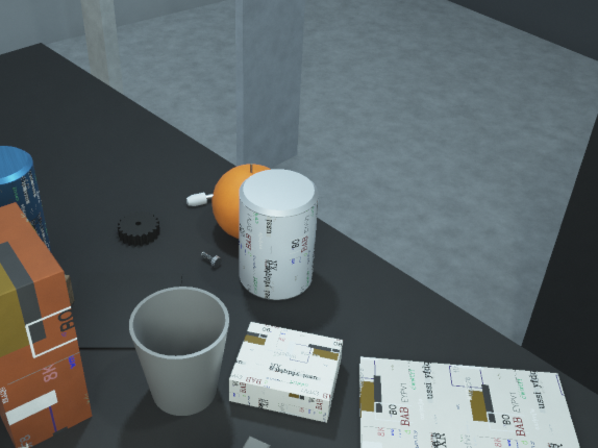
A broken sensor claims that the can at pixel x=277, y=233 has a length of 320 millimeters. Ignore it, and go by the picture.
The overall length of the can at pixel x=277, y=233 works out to 126 millimeters.
